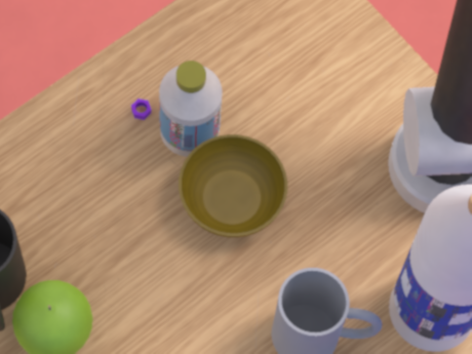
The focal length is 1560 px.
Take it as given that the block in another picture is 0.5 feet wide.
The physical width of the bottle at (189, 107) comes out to 0.2 feet.
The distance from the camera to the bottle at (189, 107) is 5.1 feet.
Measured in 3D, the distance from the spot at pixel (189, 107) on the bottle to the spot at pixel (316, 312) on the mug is 0.8 feet.
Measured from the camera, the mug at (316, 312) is 5.2 feet away.
